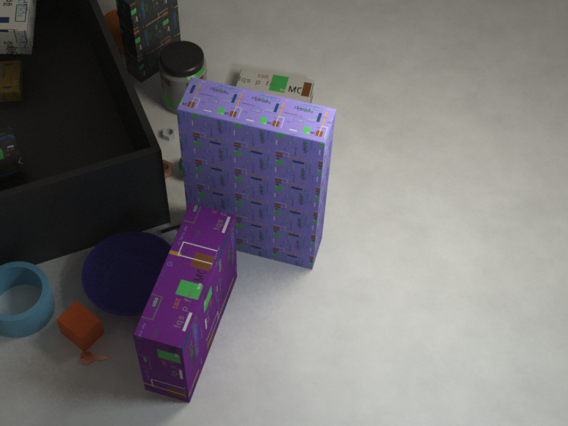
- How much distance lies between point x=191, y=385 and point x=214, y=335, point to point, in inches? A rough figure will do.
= 4
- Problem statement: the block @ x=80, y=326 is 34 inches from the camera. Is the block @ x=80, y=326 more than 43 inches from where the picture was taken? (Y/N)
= N
